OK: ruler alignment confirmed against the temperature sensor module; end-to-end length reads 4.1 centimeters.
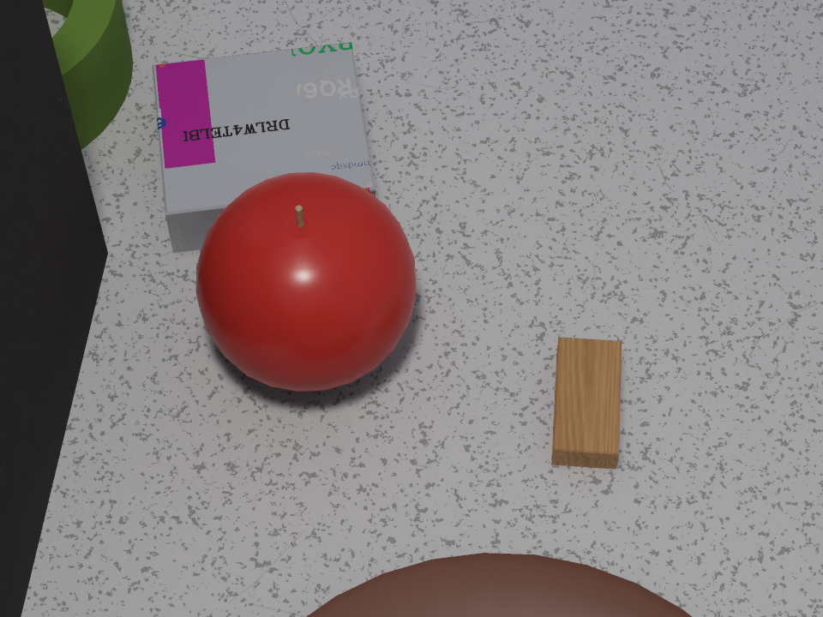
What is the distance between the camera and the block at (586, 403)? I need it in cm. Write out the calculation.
Actual span ≈ 4.9 cm
Opposite edges: (584, 466), (590, 340)
Span in the image = √((590 - 584)² + (466 - 340)²) = 126 px
Focal length ≈ 1930 px
Depth = focal length · actual span / span in the image = 1930 · 4.9 / 126 = 75.1 cm
